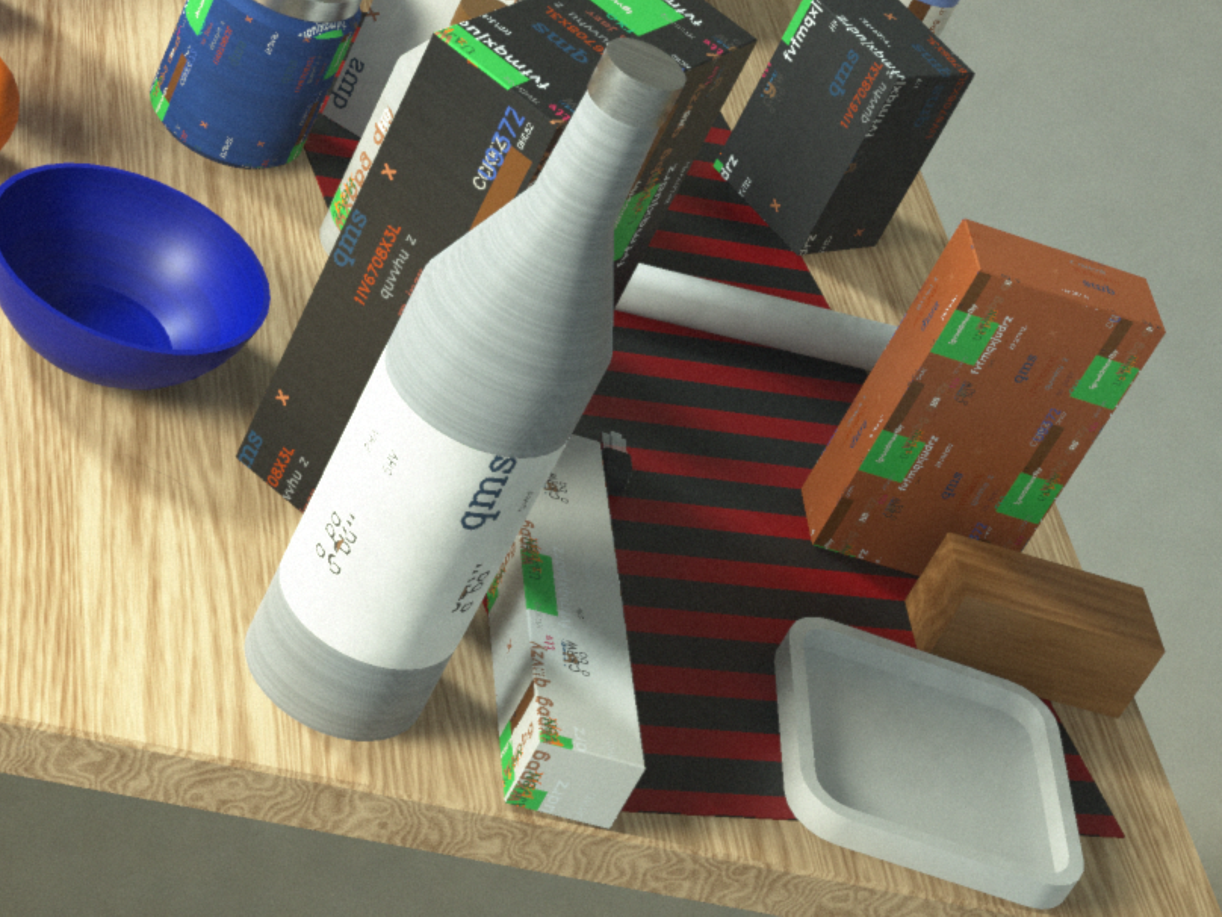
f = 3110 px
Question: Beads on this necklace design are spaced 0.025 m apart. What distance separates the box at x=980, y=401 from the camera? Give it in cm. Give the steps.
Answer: Real size ~ 17.3 cm
Opposite edges: (889, 567), (1075, 256)
Size in pixels = sqrt((1075 - 889)**2 + (567 - 256)**2) = 362 px
Distance = focal length * real size / size in pixels = 3110 * 17.3 / 362 = 148.6 cm
